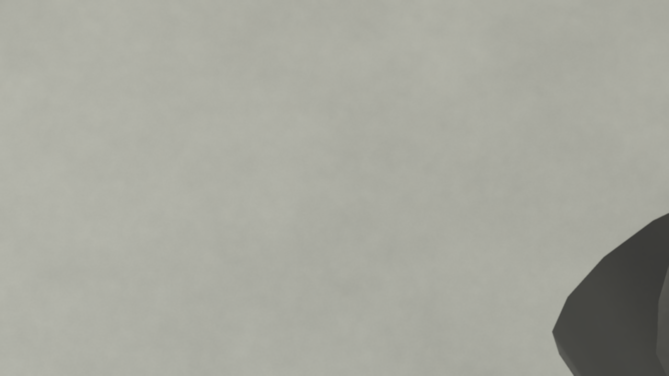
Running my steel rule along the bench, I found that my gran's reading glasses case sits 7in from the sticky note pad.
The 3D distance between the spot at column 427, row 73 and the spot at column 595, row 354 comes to 11.5in.
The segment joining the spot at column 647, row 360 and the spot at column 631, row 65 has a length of 12.1in.
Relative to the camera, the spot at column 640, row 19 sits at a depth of 43.4in.
